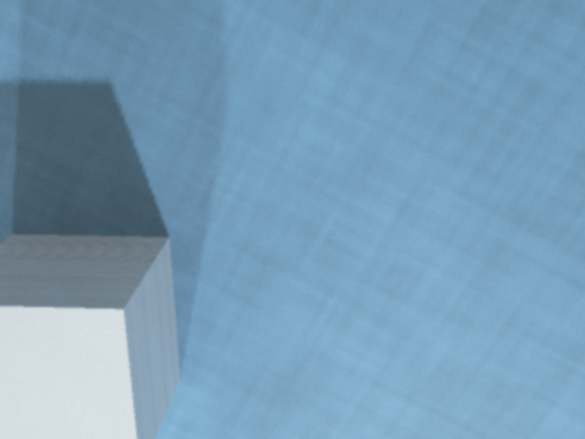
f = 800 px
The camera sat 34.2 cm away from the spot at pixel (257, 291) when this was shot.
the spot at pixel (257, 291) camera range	34.2 cm.
